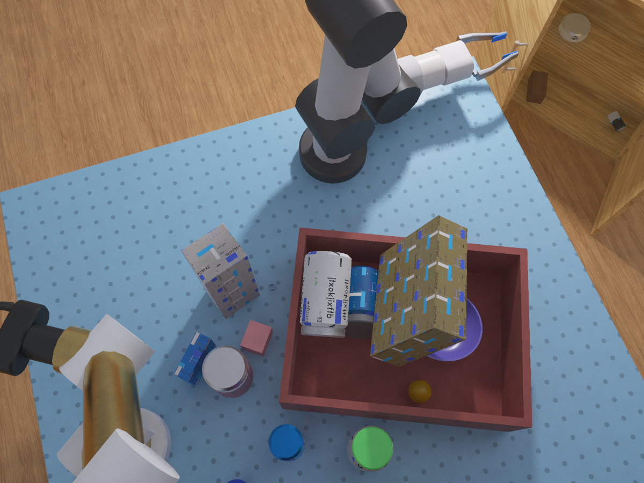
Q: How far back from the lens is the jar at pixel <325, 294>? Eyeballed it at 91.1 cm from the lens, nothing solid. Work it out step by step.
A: Actual size ≈ 13.6 cm
Opposite edges: (322, 336), (328, 251)
Apparent size = √((328 − 322)² + (336 − 251)²) = 85 px
Focal length ≈ 600 px
Depth = focal length × actual size ÷ apparent size = 600 × 13.6 ÷ 85 = 96.0 cm
